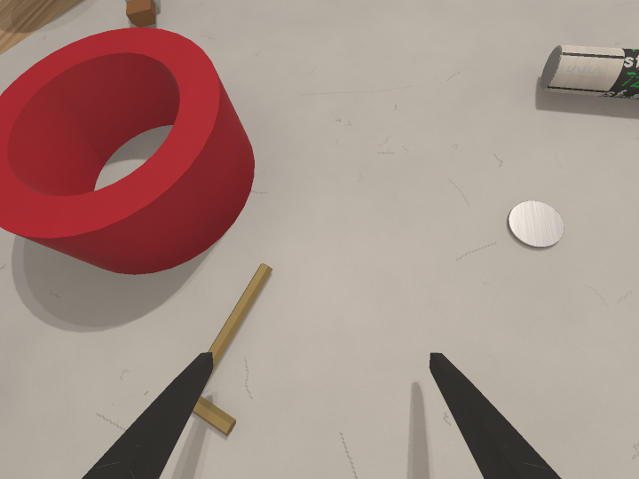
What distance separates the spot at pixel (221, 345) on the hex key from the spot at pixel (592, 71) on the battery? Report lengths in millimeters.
212 millimetres.

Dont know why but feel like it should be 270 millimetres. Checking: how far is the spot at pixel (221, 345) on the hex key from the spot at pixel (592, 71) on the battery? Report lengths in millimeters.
212 millimetres.

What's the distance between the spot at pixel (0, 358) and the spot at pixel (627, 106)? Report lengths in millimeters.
330 millimetres.

